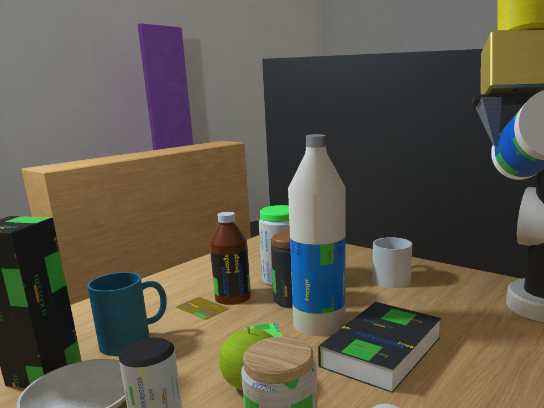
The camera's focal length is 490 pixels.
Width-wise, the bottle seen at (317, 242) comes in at 85 millimetres.
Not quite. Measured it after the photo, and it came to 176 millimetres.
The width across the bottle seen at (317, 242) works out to 176 millimetres.
